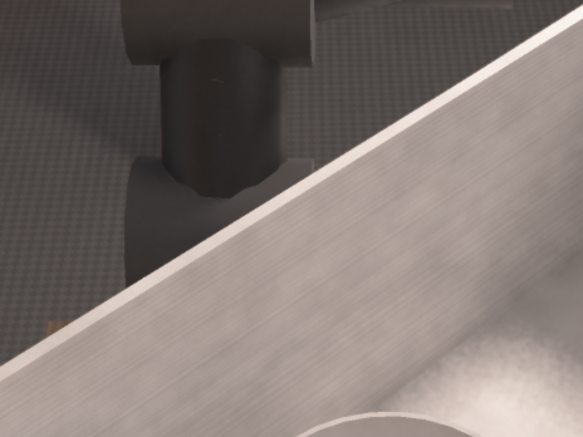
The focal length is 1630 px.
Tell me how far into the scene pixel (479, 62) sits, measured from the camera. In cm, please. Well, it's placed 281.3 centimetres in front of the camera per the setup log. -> 281.3 centimetres
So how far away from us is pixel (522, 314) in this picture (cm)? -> 114.6 centimetres
